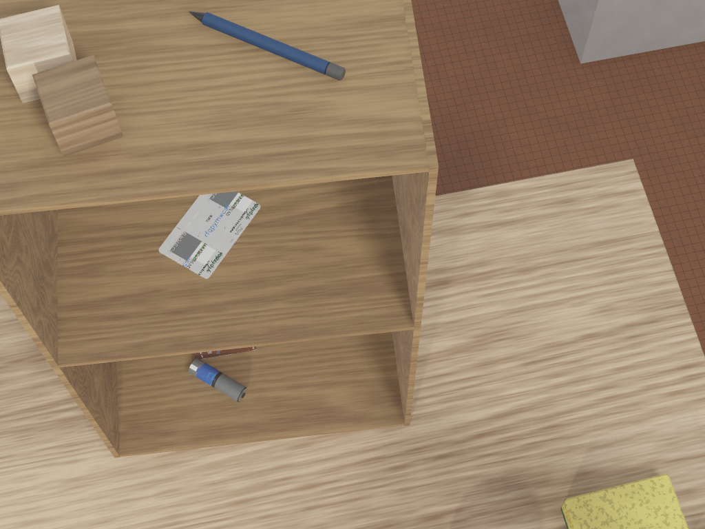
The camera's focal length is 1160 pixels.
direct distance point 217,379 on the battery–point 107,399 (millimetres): 120
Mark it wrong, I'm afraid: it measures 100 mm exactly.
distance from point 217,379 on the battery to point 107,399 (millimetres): 100
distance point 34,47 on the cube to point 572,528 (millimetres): 603
